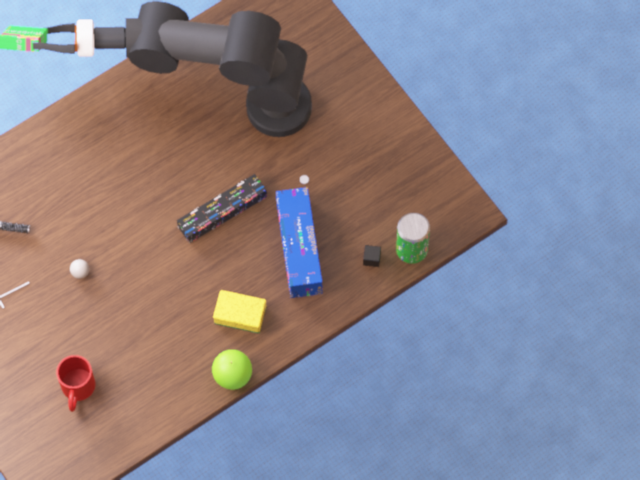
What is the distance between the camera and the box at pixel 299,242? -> approx. 4.5 meters
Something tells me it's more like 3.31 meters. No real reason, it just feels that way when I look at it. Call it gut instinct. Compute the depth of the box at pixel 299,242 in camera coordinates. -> approx. 4.5 meters
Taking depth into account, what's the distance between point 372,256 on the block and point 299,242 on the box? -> approx. 0.16 meters
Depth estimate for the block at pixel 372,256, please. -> approx. 4.52 meters
